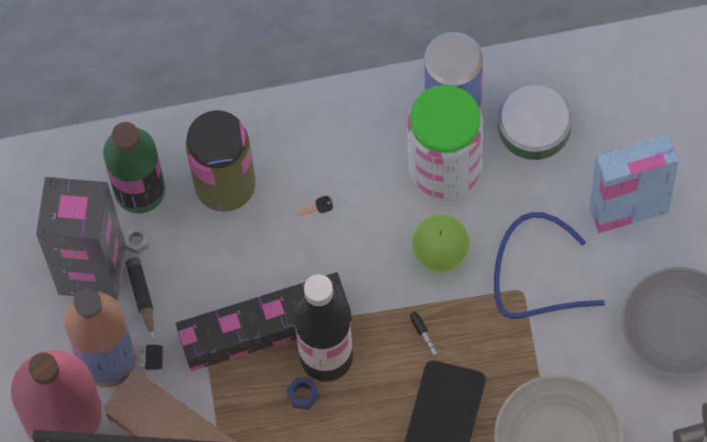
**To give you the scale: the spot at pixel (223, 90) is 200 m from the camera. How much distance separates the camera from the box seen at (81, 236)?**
I'd say 3.16 m.

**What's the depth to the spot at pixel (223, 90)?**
200 m can't be right. It looks like about 3.82 m.

